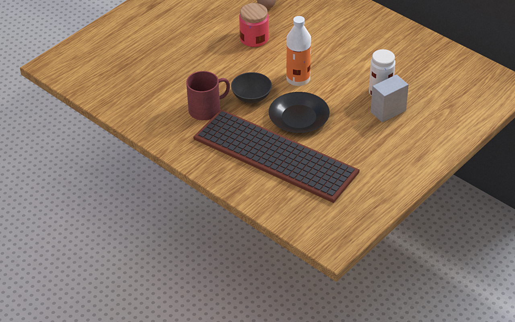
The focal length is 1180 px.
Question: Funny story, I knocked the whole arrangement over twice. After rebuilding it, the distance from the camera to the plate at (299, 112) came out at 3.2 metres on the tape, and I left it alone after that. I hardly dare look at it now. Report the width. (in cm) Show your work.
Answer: Depth = 320.0 cm, as given
Edges: (268, 112), (329, 112)
Size in the image = 329 − 268 = 61 px
Actual size = depth × size in the image / focal length = 320.0 × 61 / 1180 = 16.5 cm
